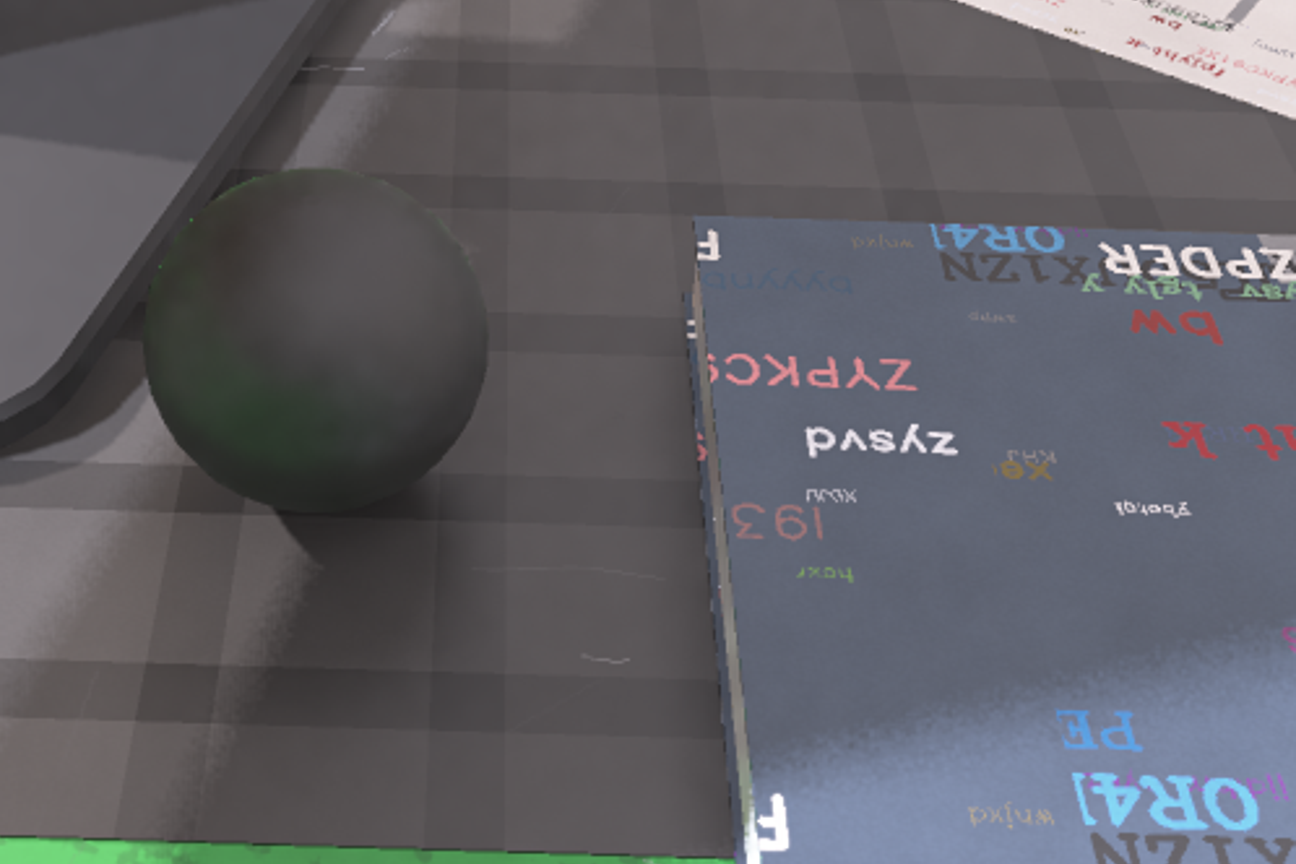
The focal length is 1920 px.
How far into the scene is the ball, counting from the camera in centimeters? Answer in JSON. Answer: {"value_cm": 29}
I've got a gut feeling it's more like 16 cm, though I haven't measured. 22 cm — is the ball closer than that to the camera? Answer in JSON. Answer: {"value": false}
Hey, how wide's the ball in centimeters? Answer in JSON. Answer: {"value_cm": 5}
